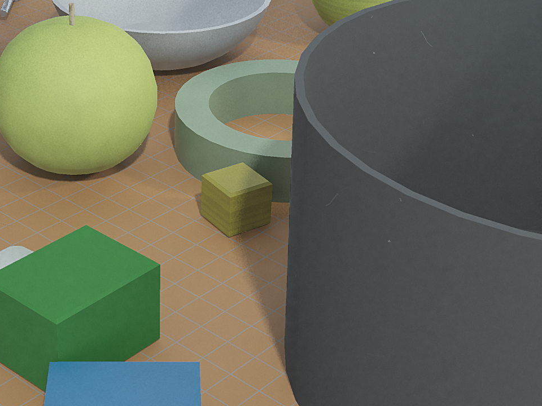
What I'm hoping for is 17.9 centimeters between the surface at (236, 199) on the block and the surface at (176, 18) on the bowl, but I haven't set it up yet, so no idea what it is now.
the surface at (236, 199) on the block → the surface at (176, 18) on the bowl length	24.1 centimeters
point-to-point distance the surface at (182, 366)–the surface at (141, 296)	3.8 centimeters
